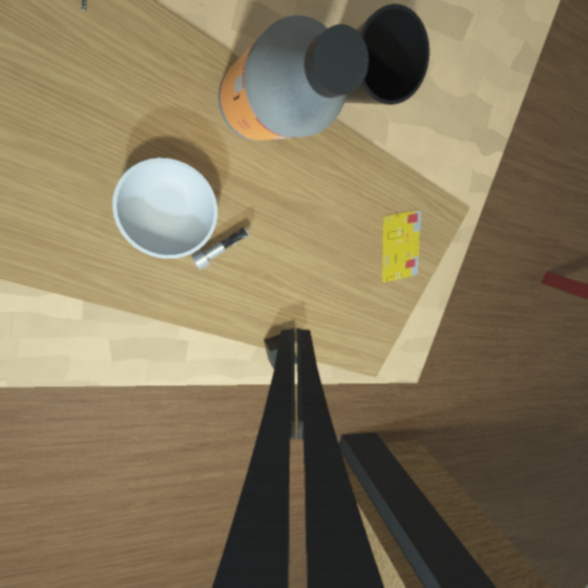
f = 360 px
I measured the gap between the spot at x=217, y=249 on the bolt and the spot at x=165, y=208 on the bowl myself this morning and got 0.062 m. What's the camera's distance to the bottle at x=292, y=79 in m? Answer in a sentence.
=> The camera is 0.198 m from the bottle at x=292, y=79.
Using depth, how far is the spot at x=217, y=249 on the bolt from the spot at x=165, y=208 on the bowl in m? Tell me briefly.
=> 0.062 m
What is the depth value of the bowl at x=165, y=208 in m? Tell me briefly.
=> Depth: 0.34 m.
